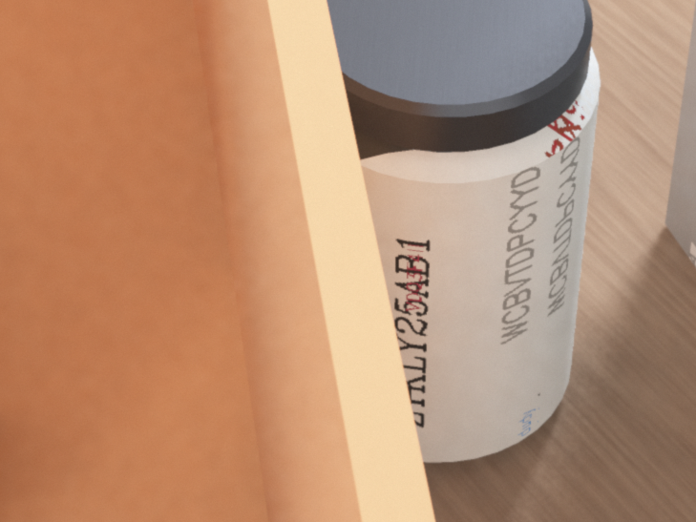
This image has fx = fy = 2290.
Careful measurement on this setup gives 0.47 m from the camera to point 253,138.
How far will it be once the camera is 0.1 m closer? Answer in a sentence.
That comes to 0.37 m.
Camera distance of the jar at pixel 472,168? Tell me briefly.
0.511 m.
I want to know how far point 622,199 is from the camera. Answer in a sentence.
That's 0.656 m.
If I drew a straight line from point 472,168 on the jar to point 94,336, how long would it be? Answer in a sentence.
It comes to 0.149 m.
